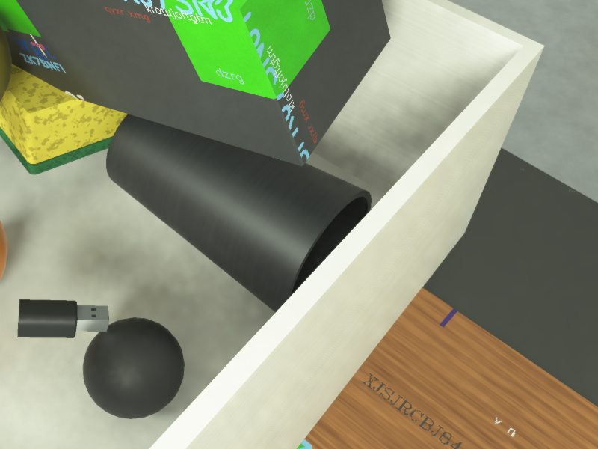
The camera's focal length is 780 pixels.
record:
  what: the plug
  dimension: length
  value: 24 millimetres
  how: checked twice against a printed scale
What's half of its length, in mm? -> 12 millimetres
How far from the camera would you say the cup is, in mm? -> 244 millimetres
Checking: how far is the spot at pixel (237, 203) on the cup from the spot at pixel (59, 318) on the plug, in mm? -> 63 millimetres
